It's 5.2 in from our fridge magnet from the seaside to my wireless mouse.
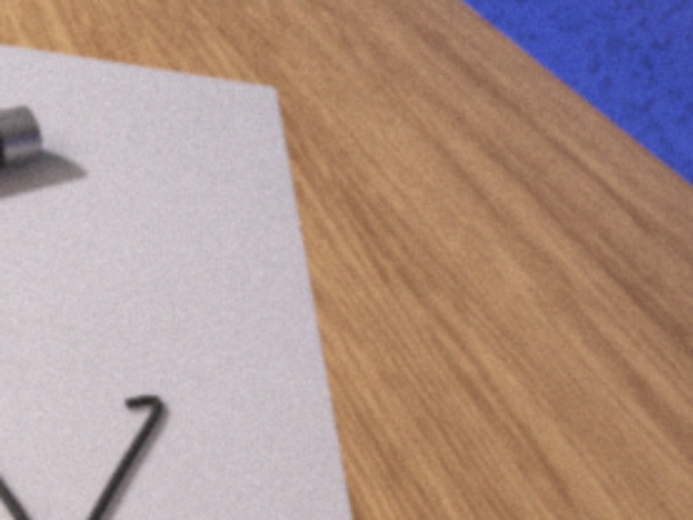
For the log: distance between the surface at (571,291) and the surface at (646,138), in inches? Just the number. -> 11.6
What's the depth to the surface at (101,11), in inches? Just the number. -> 20.6
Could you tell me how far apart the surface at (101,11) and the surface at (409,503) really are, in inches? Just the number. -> 15.5
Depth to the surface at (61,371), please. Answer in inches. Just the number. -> 11
